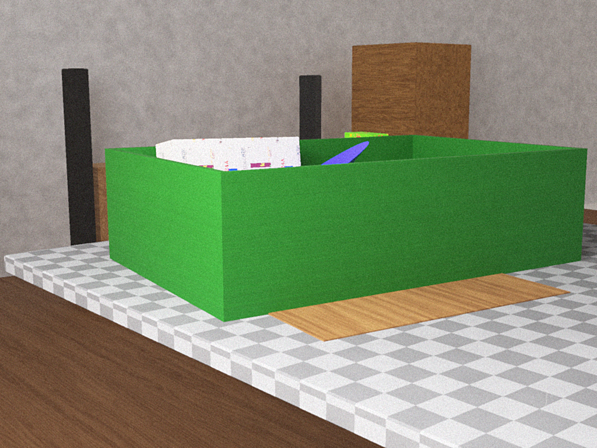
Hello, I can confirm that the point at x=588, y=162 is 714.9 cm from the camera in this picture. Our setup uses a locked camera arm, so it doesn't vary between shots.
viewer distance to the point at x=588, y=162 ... 714.9 cm
